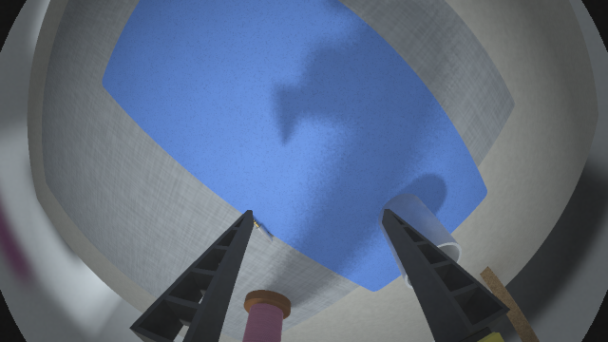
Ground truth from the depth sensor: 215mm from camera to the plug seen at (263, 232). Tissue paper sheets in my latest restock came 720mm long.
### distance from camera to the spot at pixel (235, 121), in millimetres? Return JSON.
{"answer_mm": 178}

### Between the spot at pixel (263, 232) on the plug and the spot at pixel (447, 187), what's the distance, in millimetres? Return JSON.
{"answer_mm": 222}

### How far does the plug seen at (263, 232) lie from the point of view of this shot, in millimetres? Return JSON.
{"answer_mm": 215}

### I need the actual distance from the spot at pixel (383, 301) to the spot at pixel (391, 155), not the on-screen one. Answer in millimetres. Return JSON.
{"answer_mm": 1844}

